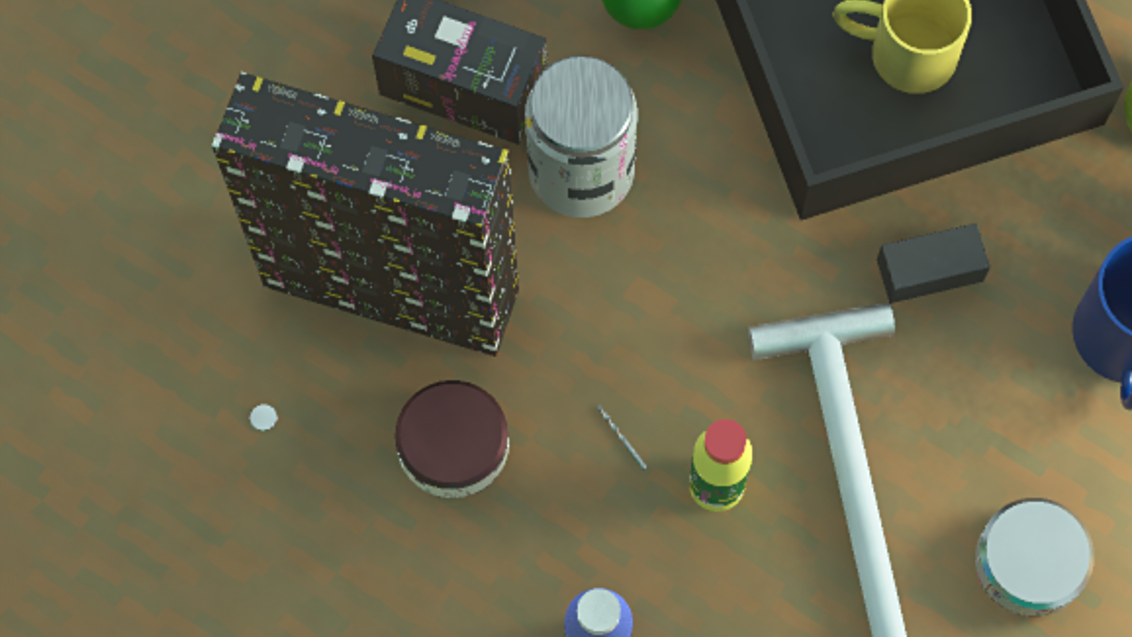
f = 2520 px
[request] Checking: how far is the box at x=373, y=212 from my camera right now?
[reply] Estimated at 5.6 ft.
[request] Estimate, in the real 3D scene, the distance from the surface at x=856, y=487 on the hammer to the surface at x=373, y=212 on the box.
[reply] 1.4 ft
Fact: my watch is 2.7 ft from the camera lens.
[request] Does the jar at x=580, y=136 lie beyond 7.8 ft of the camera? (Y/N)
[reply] N.
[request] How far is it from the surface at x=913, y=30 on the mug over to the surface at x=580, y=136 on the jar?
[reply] Around 1.1 ft.
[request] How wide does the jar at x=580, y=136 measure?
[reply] The jar at x=580, y=136: about 0.3 ft.
